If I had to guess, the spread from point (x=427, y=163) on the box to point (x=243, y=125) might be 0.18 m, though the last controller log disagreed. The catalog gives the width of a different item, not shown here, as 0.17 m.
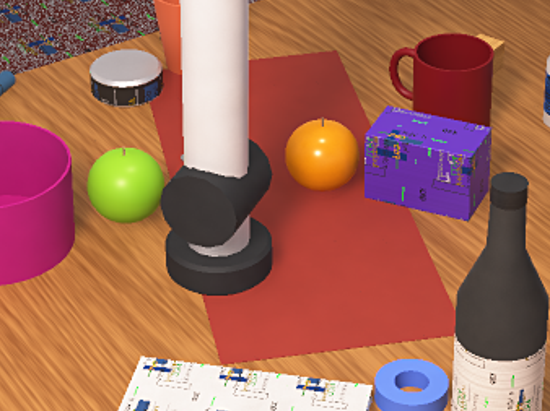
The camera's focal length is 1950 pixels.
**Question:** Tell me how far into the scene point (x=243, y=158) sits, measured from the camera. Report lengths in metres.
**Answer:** around 1.9 m

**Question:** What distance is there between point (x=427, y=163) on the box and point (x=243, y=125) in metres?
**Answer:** around 0.25 m

